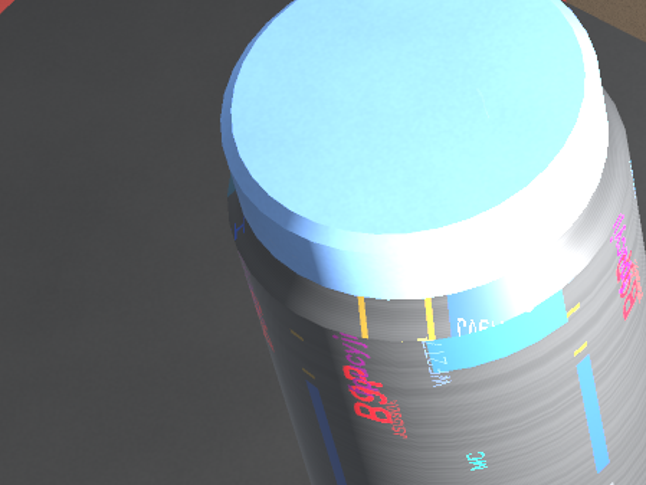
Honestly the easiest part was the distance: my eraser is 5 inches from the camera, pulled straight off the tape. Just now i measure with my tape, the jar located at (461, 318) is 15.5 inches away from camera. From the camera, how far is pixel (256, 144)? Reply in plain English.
The scene depth at pixel (256, 144) is 15.6 inches.
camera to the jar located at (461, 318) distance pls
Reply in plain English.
Seen from the camera, the jar located at (461, 318) lies at a depth of 15.5 inches.
